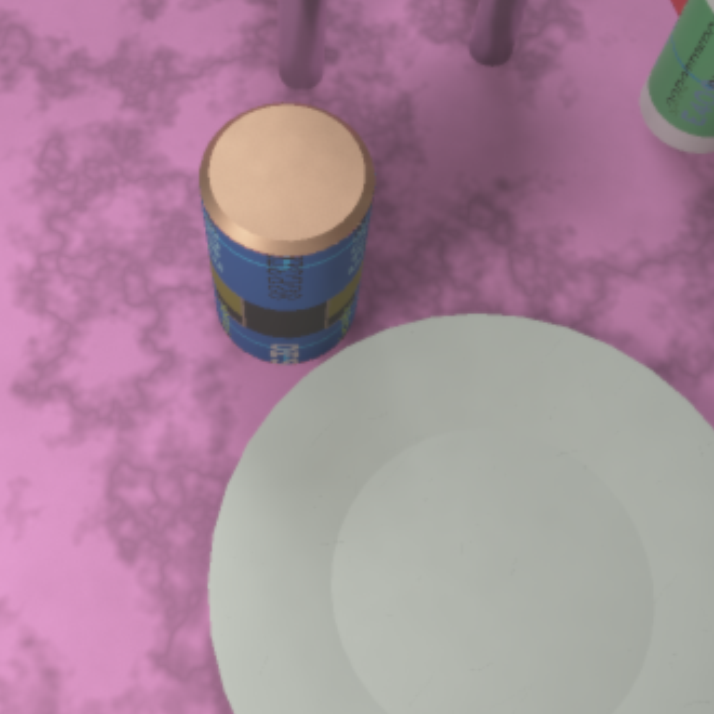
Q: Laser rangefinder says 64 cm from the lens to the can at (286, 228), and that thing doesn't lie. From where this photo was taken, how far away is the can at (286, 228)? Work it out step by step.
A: Depth = 64.0 cm (your figure)
No estimate is needed, so the answer is 64.0 cm.
